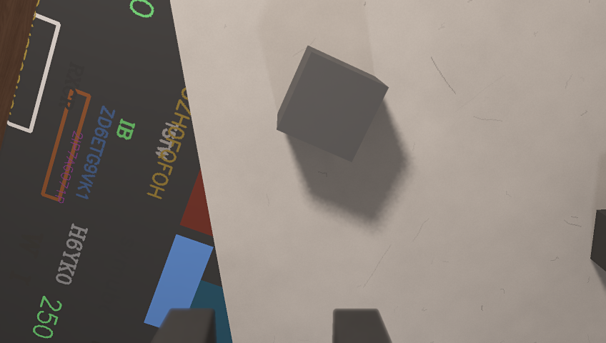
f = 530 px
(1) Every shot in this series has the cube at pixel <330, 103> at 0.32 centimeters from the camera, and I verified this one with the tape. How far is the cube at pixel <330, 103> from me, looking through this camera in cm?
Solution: That 0.32 centimeters doesn't fit this picture. I'd estimate 27 centimeters.
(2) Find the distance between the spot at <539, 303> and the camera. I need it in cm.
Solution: 36.1 centimeters
